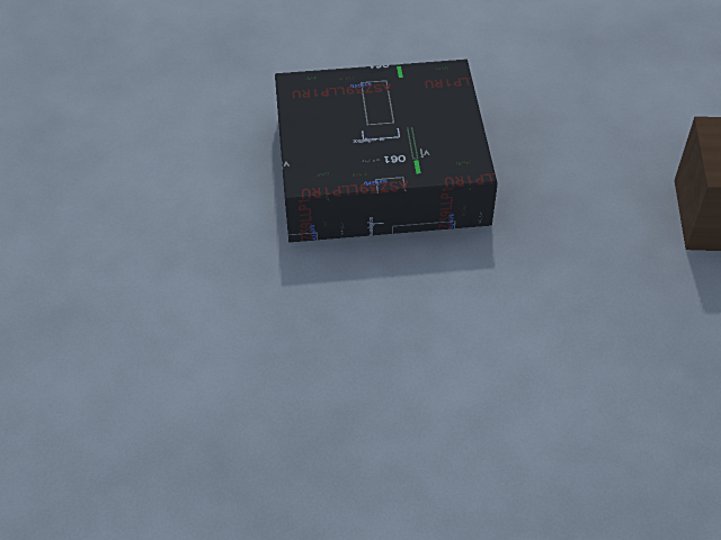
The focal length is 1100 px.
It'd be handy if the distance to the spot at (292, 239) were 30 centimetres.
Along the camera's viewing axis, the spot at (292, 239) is 45 centimetres out.
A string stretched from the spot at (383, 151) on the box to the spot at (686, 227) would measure 13 centimetres.
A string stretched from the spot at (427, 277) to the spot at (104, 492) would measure 15 centimetres.
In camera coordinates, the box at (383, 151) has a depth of 45 centimetres.
